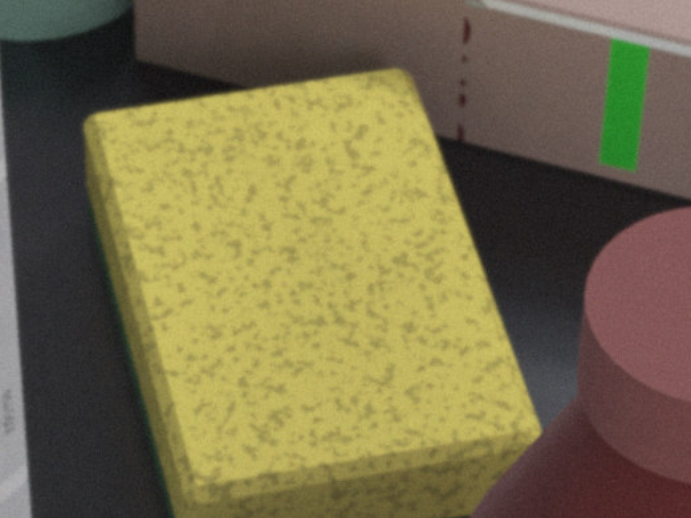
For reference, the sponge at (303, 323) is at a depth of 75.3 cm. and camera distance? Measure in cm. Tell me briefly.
75.3 cm.
